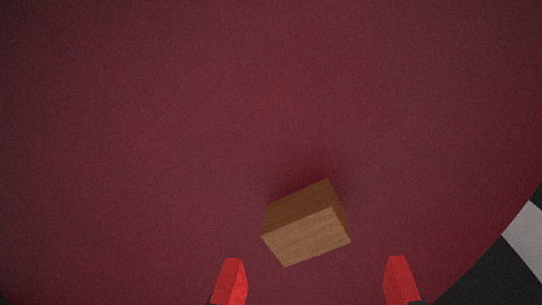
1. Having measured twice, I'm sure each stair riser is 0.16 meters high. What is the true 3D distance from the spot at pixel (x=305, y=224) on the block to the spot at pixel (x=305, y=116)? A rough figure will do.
0.07 meters.
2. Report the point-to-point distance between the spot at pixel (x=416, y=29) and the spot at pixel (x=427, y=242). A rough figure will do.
0.18 meters.
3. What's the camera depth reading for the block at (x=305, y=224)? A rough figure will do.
0.16 meters.
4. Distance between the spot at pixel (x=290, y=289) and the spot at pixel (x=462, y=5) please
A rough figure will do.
0.29 meters.
